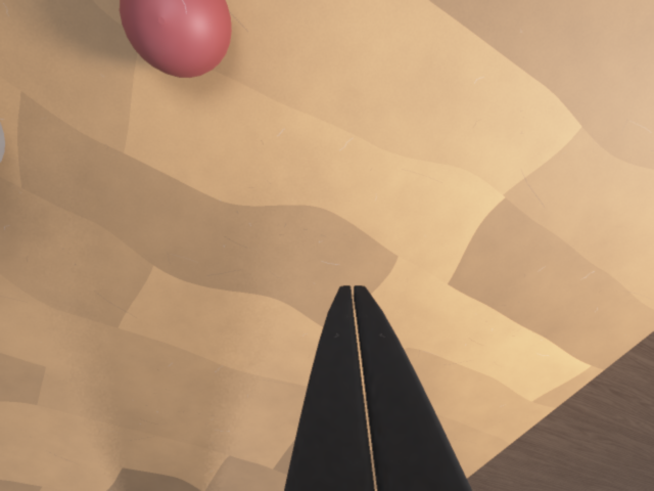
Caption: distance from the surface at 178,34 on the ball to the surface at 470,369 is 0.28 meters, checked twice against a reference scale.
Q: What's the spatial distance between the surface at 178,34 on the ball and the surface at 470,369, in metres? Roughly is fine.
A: 0.28 meters
